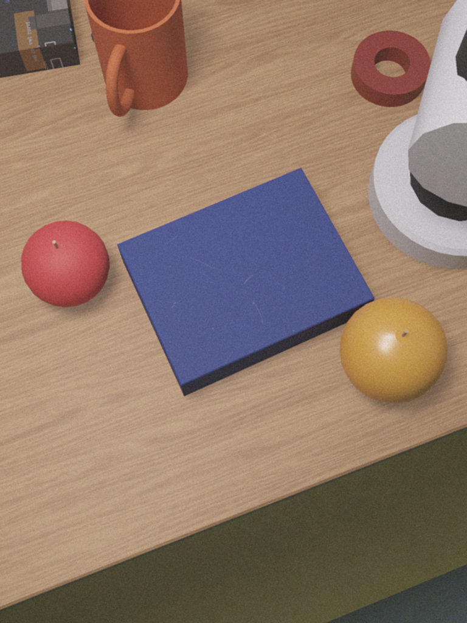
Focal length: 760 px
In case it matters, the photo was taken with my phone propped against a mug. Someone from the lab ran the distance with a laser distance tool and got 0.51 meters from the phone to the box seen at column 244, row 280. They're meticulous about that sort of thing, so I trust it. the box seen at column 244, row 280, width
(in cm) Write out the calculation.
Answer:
Distance ~ 51.0 cm (given)
Opposite edges: (149, 320), (339, 235)
Size in the image = sqrt((339 - 149)**2 + (320 - 235)**2) = 208 px
Real size = distance * size in the image / focal length = 51.0 * 208 / 760 = 14.0 cm
